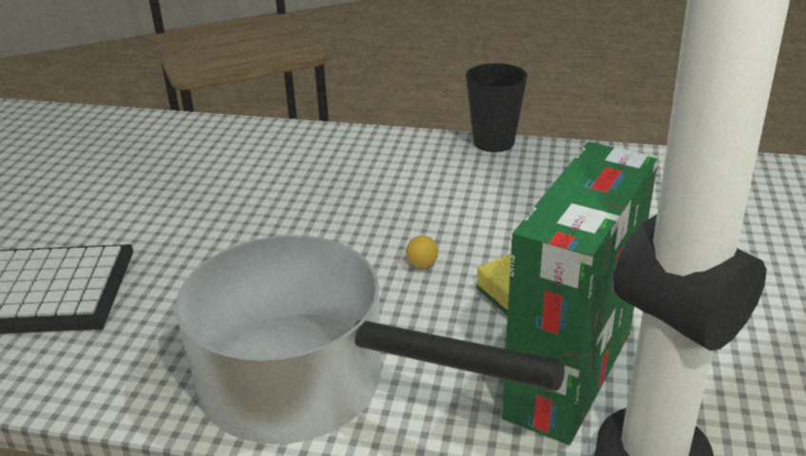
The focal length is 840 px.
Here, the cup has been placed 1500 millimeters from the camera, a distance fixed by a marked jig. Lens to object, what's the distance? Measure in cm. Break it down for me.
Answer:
Distance ~ 150.0 cm (as stated)
No estimate is needed, so the answer is 150.0 cm.
